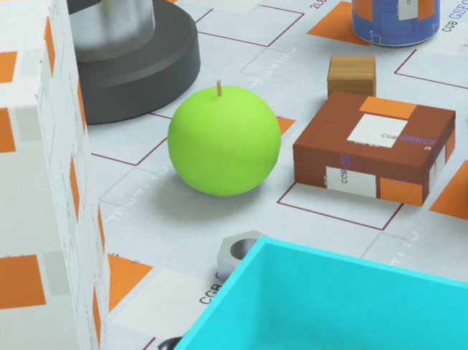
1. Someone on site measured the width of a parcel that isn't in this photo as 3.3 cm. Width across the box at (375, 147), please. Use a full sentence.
The box at (375, 147) measures 9.3 cm across.
